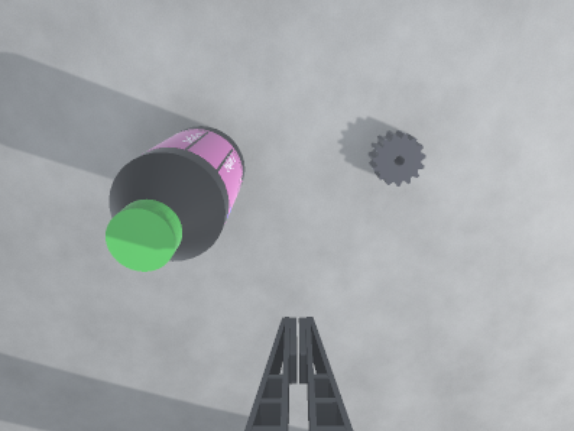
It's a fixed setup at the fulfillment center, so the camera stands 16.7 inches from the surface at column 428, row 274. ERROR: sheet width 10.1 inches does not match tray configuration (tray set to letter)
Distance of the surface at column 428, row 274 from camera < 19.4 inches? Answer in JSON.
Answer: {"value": true}
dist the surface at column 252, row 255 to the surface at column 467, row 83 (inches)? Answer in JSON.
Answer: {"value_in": 10.2}
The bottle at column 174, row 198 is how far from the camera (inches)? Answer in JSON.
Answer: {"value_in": 9.7}
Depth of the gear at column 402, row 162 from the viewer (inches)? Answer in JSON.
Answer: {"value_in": 14.3}
